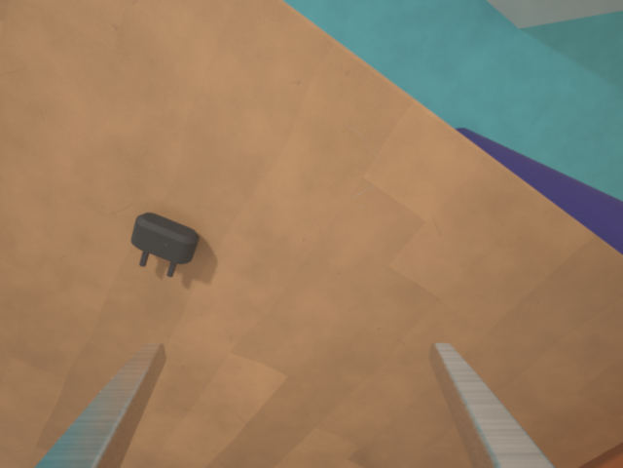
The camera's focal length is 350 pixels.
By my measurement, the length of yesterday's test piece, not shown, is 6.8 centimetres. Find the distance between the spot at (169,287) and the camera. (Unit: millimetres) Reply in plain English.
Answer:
The depth is 253 millimetres.
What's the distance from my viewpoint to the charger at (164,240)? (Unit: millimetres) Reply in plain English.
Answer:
Somewhere near 216 millimetres.
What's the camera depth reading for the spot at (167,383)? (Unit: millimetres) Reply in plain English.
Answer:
298 millimetres from the camera.
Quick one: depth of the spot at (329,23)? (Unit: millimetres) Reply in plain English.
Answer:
976 millimetres, roughly.
